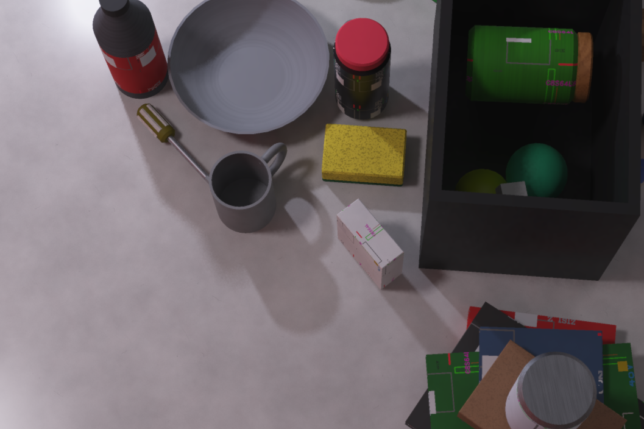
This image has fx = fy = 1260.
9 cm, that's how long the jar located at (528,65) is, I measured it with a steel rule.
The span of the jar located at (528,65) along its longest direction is 9 cm.
